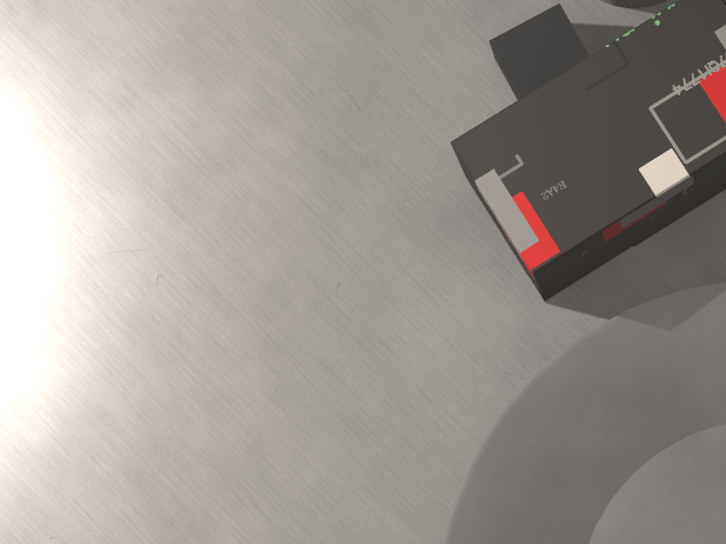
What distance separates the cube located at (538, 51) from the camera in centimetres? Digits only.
129
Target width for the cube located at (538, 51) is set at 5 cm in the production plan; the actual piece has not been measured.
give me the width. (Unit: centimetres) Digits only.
3
